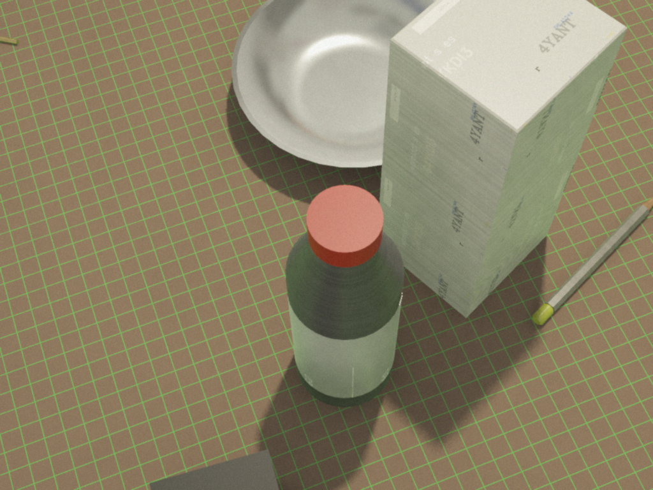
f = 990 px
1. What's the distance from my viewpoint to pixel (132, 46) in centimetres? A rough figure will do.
62
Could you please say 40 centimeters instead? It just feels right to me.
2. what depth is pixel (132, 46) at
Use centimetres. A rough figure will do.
62
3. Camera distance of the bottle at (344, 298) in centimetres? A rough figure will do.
41
